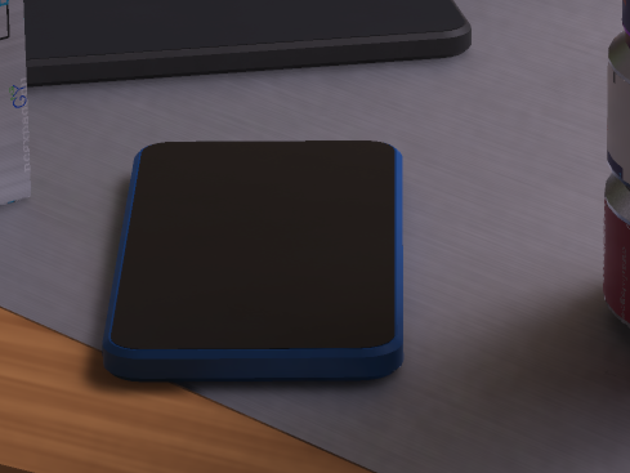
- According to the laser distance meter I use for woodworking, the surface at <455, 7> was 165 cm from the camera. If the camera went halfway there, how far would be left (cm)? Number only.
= 82.5
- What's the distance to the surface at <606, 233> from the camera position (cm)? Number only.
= 136.1
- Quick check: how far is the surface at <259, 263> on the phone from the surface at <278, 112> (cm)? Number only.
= 18.5
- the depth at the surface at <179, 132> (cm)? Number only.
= 154.8
